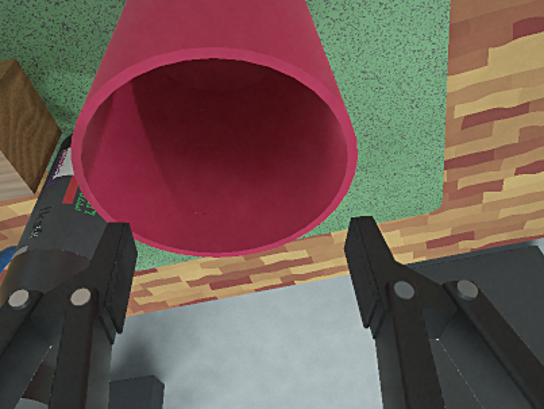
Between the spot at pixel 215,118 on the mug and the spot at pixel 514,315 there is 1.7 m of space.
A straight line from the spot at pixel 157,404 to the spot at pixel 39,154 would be 2.508 m long.
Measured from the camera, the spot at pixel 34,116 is 0.258 m away.
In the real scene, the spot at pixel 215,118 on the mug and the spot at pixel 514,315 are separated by 1.7 m, point to point.
